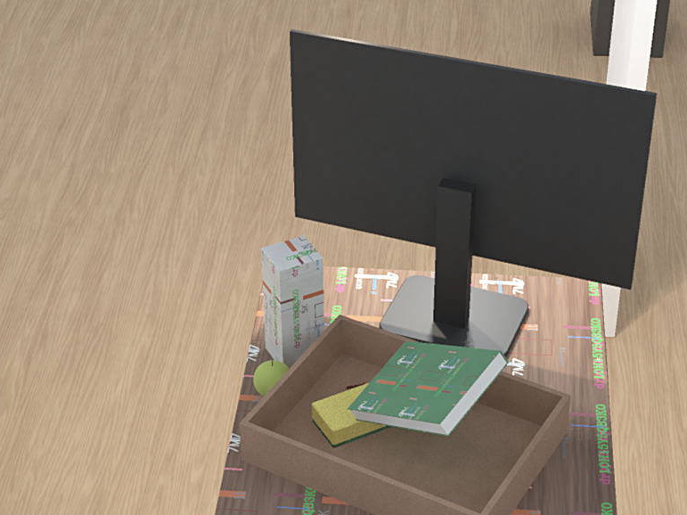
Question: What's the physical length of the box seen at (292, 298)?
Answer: 0.2 m

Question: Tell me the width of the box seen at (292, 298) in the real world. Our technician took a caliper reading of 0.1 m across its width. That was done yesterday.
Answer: 0.1 m

